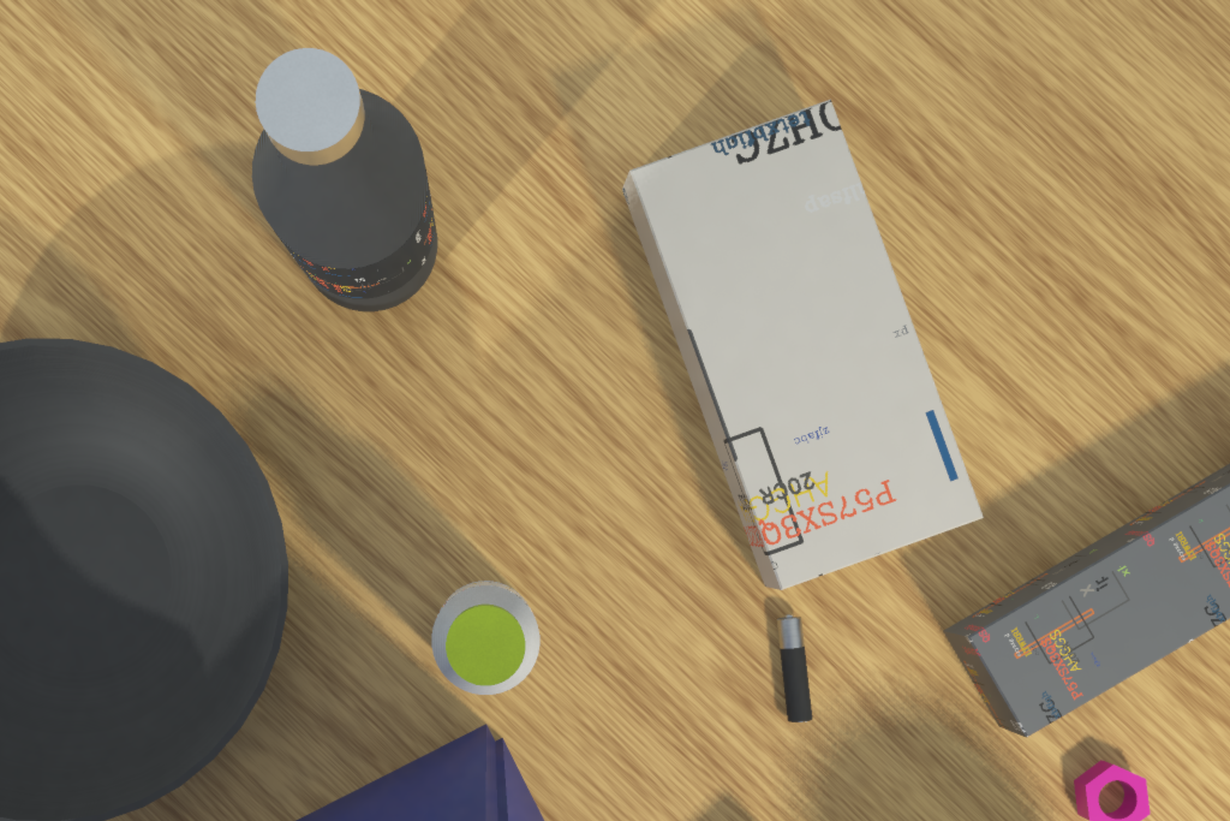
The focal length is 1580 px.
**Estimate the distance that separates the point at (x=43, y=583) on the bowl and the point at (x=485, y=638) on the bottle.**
roughly 207 millimetres

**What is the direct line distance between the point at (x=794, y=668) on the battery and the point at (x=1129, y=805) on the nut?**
roughly 154 millimetres

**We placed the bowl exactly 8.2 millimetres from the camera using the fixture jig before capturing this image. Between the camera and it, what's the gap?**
About 674 millimetres, going by the photo. Is 8.2 millimetres a typo?

